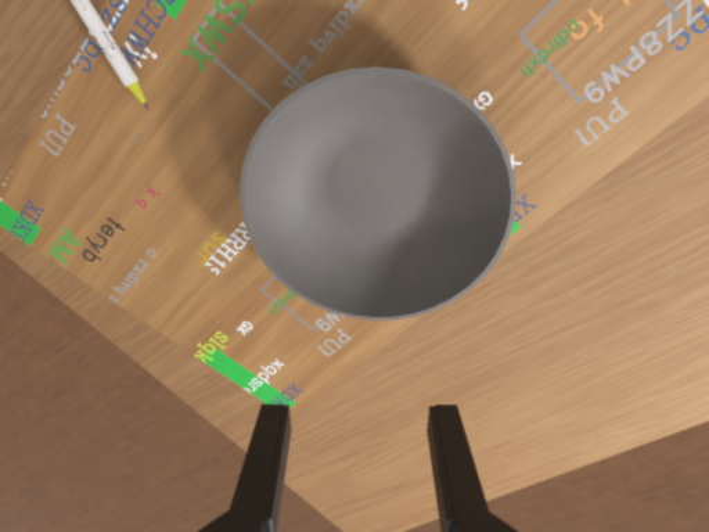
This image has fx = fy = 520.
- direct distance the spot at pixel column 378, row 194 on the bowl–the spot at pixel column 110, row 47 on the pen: 18.9 centimeters
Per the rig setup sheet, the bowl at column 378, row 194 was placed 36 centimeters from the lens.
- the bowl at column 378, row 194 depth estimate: 36 centimeters
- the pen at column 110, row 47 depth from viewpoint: 32 centimeters
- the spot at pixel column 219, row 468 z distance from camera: 208.1 centimeters
